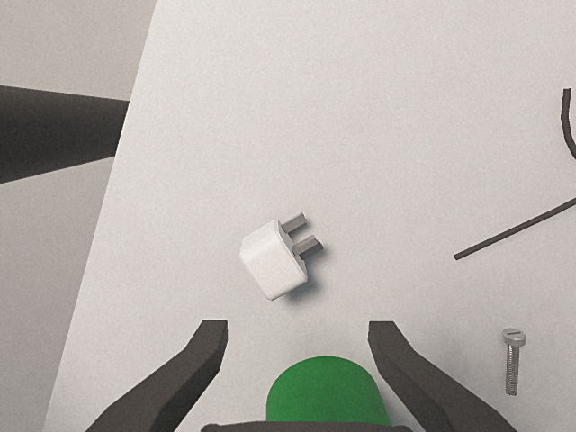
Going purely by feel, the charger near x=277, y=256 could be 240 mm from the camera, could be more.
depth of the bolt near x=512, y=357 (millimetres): 278
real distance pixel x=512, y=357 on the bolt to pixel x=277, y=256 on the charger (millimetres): 201
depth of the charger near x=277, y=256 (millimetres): 218
